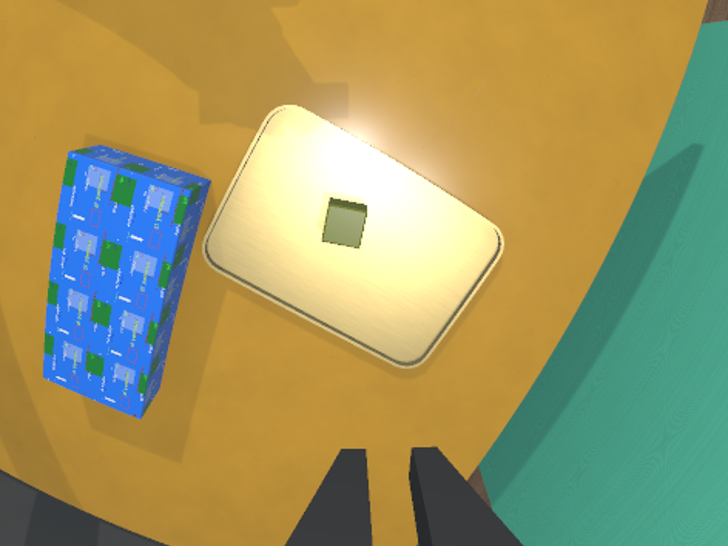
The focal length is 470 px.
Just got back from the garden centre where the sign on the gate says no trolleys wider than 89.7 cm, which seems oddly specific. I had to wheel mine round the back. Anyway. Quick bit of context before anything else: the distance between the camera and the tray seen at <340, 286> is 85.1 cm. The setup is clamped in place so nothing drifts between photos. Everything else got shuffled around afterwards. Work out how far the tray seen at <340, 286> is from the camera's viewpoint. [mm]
851
